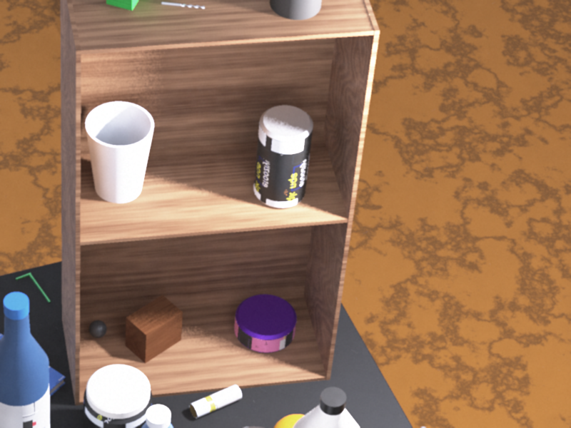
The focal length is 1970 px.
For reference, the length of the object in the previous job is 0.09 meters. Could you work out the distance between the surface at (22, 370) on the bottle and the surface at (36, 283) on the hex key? 0.4 meters
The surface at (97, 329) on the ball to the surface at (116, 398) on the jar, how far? 0.2 meters
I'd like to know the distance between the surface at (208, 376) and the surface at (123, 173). 0.4 meters
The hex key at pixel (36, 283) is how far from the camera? 2.8 meters
